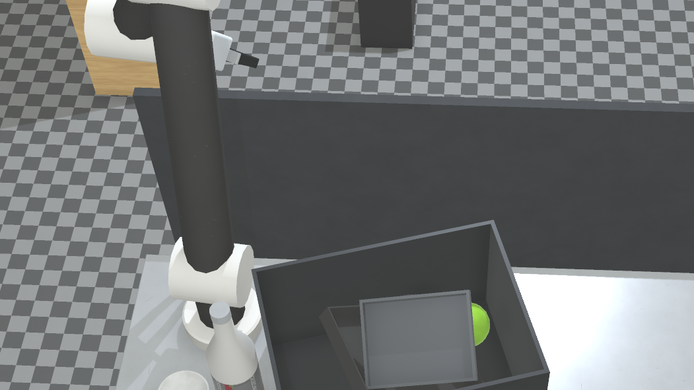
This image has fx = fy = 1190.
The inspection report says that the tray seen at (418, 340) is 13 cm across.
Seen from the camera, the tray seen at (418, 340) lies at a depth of 136 cm.
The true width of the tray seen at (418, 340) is 13 cm.
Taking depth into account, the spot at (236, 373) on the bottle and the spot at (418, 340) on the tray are 21 cm apart.
